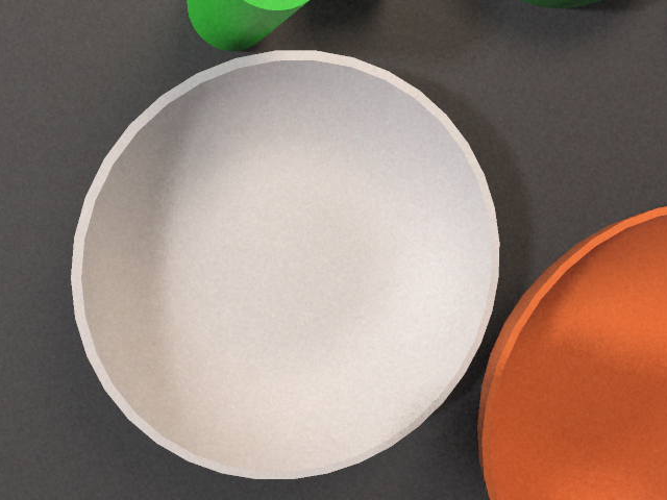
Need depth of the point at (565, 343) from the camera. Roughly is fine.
28 centimeters
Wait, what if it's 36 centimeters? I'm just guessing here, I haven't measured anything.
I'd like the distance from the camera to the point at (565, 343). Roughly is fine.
28 centimeters
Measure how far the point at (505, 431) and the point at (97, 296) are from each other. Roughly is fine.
17 centimeters
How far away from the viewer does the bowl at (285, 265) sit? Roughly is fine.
23 centimeters
